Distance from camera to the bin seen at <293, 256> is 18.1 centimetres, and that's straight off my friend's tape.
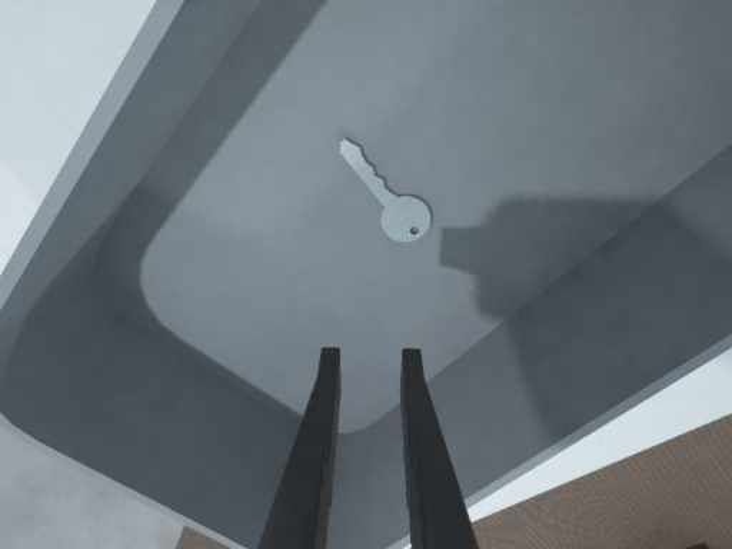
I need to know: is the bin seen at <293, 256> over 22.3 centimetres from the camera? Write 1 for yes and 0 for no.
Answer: 0
